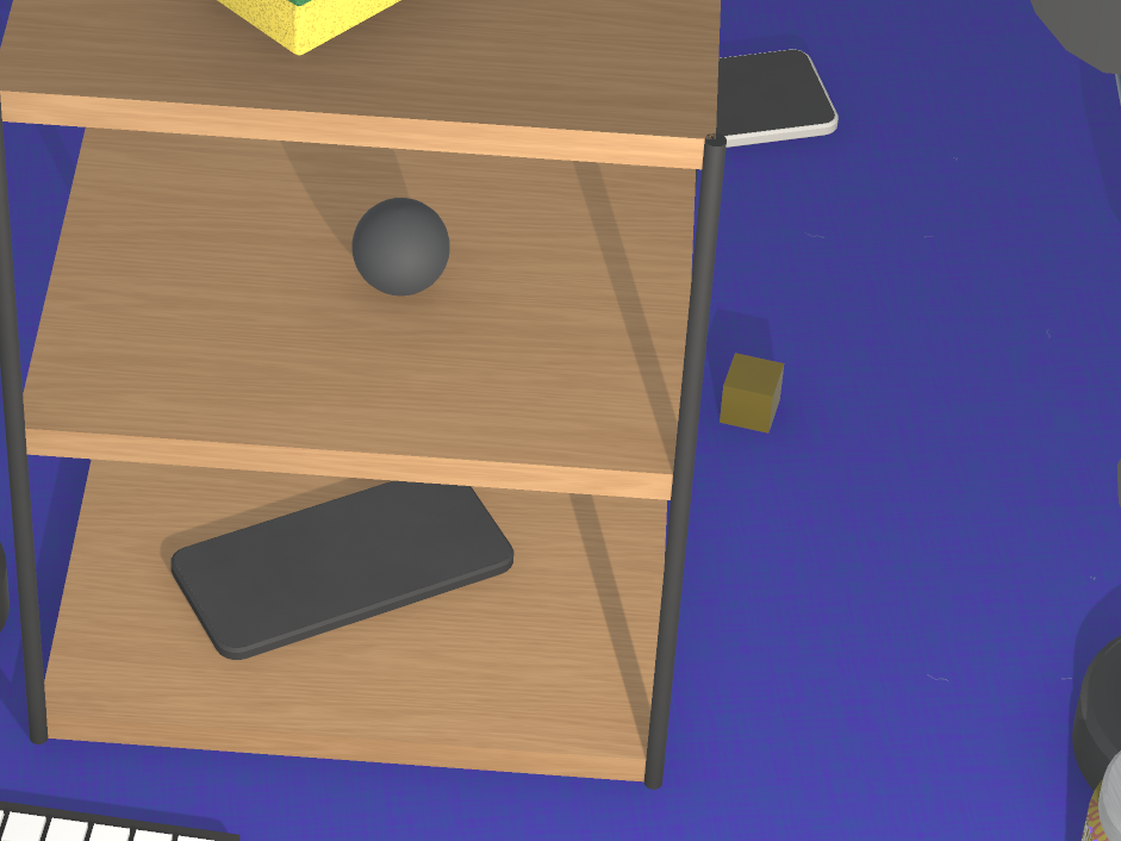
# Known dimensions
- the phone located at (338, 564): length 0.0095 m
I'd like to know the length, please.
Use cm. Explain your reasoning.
0.0095 m can't be right, so I'll go by the picture.
Depth ≈ 173.3 cm
Opposite edges: (194, 609), (489, 512)
Span in pixels = sqrt((489 - 194)^2 + (609 - 512)^2) = 311 px
Focal length ≈ 3670 px
Real span = depth * span in pixels / focal length = 173.3 * 311 / 3670 = 14.7 cm
